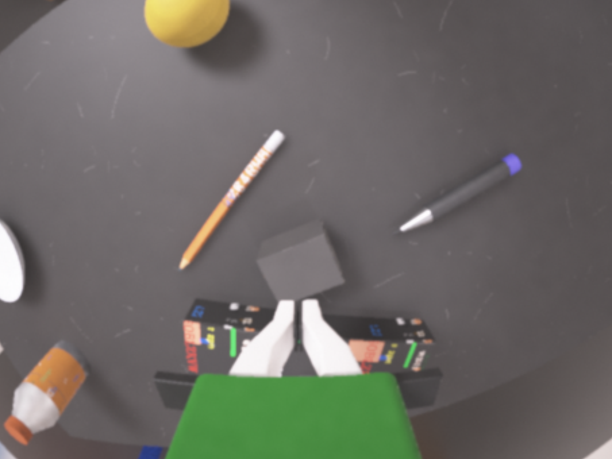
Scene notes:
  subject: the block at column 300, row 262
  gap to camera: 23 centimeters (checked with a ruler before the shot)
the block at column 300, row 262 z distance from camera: 23 centimeters
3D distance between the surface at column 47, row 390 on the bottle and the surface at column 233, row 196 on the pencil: 31.2 centimeters
